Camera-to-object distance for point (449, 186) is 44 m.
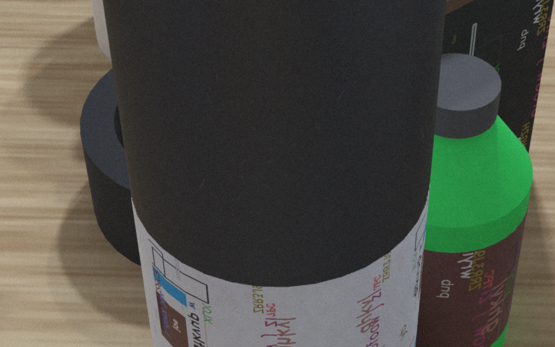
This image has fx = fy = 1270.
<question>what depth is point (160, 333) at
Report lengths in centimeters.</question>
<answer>39 centimeters</answer>
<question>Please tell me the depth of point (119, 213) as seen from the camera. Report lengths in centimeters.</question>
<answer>54 centimeters</answer>
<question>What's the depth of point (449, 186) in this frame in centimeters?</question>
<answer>It looks closer to 44 centimeters, so I'd double-check that 44 m.</answer>
